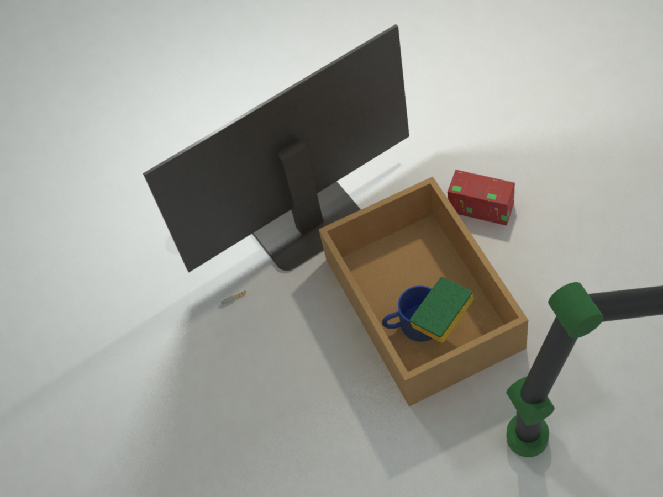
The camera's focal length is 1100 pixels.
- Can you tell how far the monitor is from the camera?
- 7 feet
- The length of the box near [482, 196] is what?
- 0.5 feet
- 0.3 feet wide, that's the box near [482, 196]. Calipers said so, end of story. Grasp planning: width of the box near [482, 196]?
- 0.3 feet
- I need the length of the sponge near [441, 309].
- 0.4 feet
